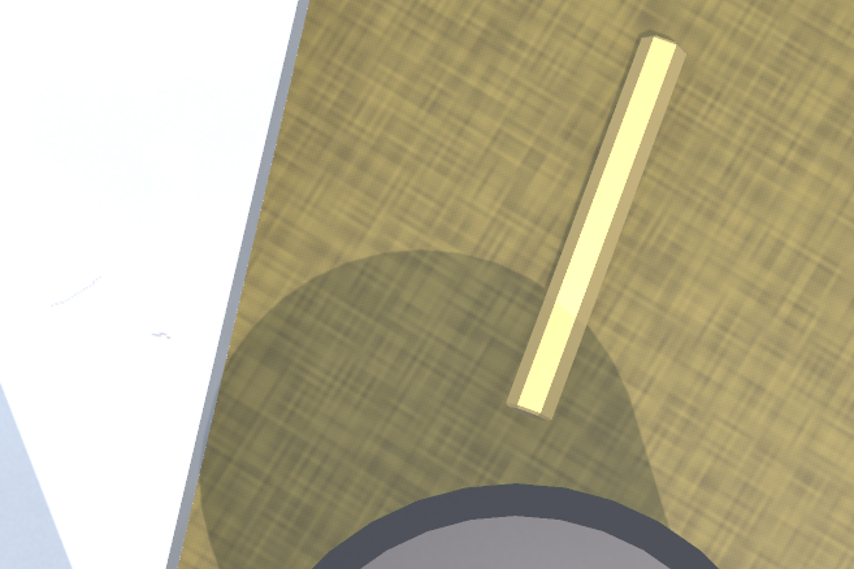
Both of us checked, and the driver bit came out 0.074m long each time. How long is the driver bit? 0.074m
